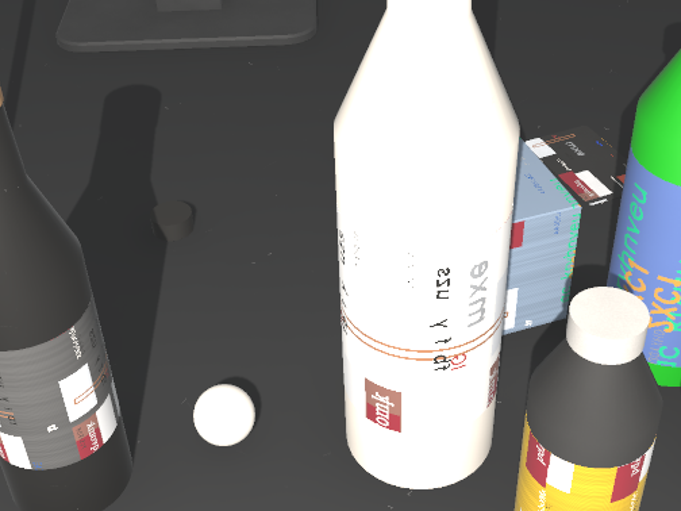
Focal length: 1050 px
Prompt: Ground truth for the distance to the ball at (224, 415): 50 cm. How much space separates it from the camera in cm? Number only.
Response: 50

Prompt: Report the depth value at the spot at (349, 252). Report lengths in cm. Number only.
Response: 42.7

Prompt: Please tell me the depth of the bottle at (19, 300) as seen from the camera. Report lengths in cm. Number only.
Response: 40.4

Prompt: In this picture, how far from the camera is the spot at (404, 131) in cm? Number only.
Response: 37.9

